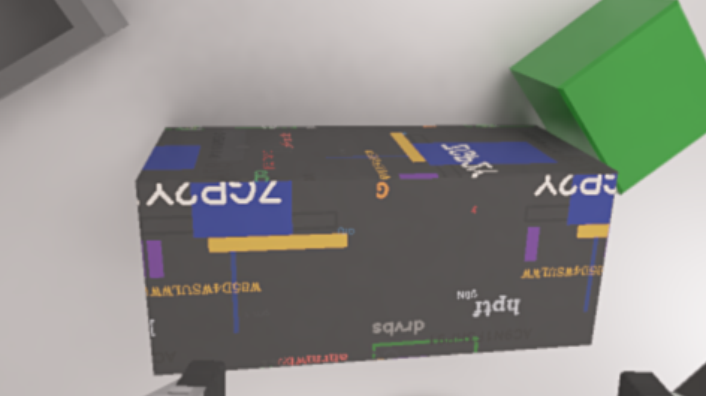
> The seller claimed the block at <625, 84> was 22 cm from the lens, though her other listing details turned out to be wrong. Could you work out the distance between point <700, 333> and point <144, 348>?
roughly 28.2 cm
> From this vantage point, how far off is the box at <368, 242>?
roughly 22.4 cm
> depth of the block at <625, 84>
roughly 24.3 cm
